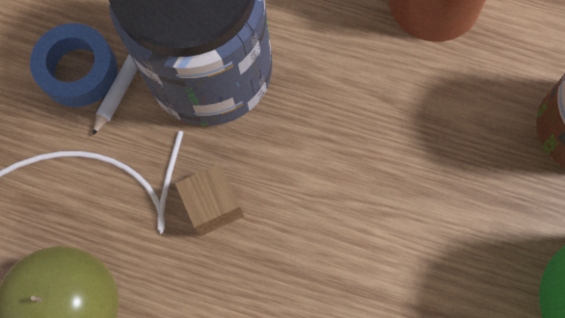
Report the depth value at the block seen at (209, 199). about 18.3 in
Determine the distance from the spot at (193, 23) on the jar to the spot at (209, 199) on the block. about 4.7 in
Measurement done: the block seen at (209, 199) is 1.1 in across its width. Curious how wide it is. 1.1 in
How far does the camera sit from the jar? about 14.8 in
